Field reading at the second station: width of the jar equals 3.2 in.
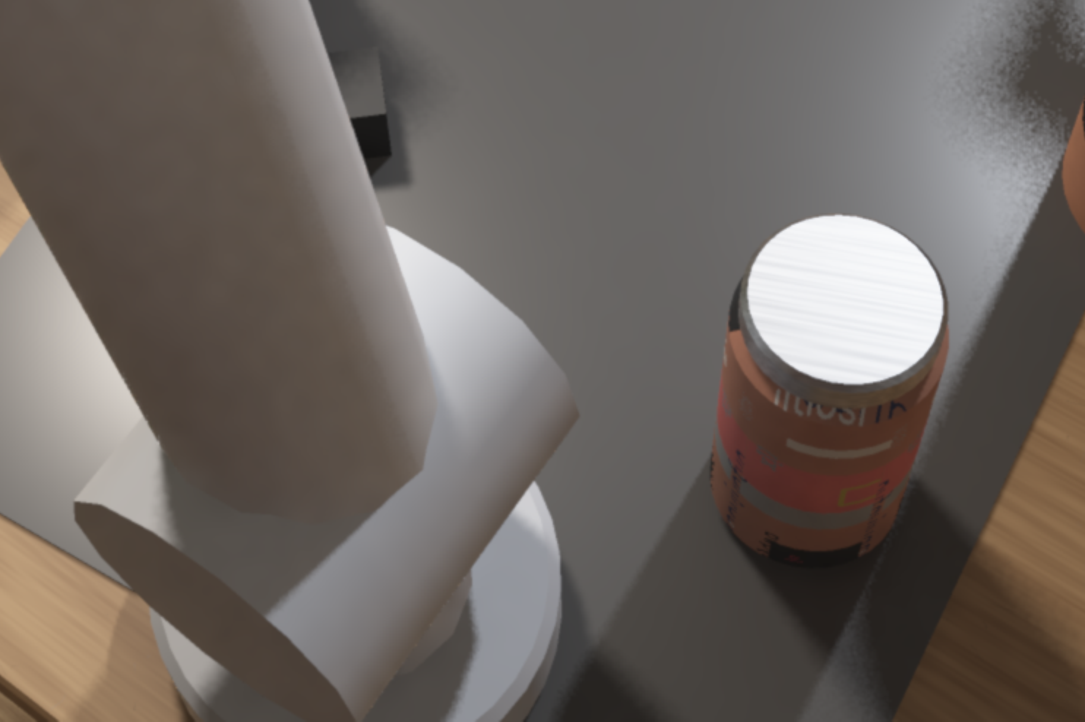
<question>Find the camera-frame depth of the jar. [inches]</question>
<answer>33</answer>
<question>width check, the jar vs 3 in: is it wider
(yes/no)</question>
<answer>Yes</answer>
